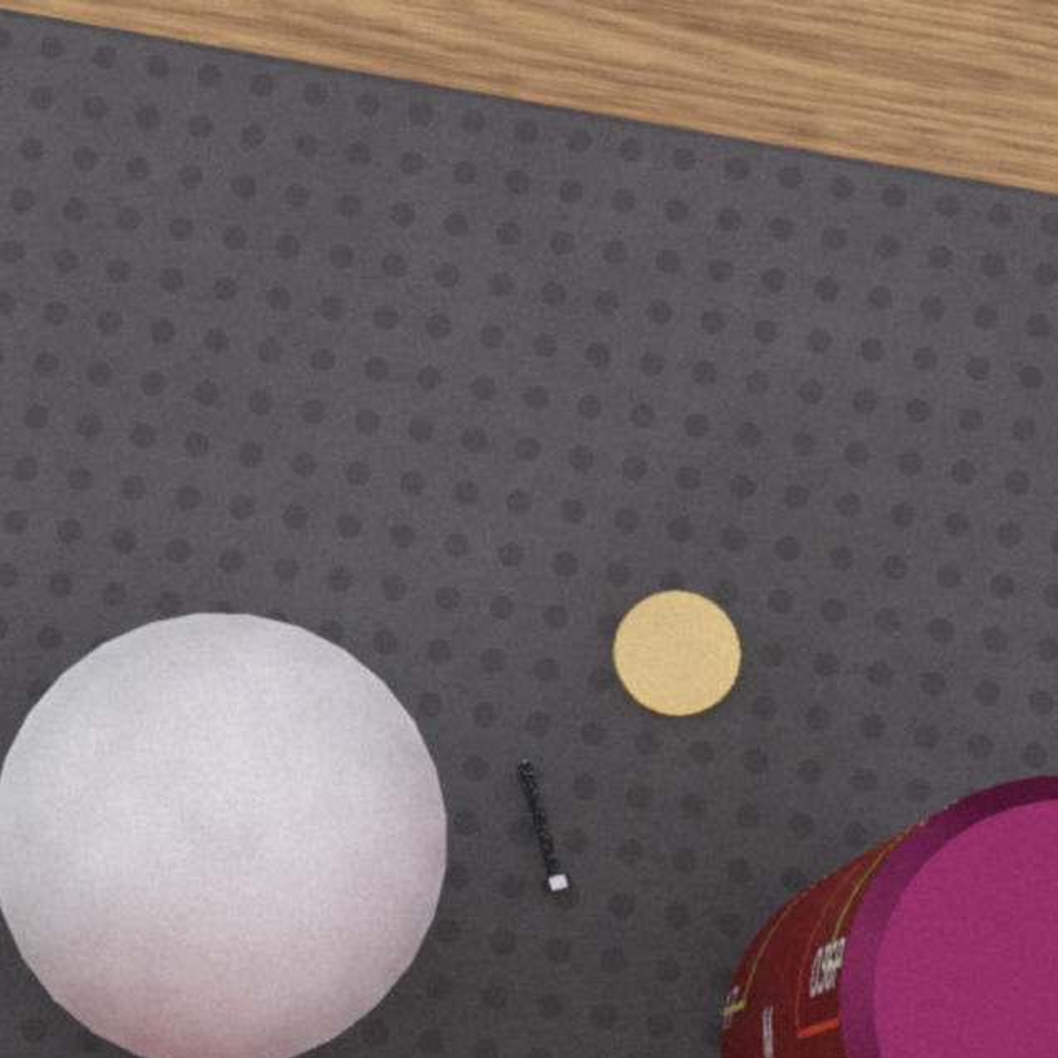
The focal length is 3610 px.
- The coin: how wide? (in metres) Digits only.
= 0.022
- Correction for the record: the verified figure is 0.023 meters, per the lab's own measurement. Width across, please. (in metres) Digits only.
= 0.023
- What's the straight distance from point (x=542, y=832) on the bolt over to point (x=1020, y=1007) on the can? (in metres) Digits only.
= 0.141
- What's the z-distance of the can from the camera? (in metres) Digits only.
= 0.522
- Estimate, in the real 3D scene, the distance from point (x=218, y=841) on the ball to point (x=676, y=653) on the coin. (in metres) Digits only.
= 0.12
